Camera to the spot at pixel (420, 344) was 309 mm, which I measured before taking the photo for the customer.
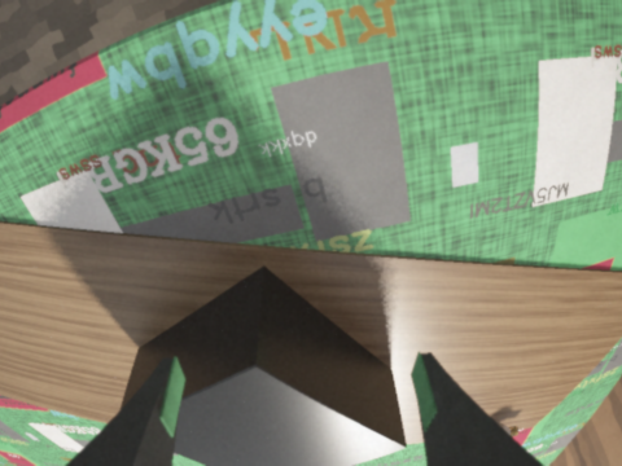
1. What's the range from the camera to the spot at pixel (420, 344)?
309 mm.
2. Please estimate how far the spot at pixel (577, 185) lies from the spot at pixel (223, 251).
Around 247 mm.
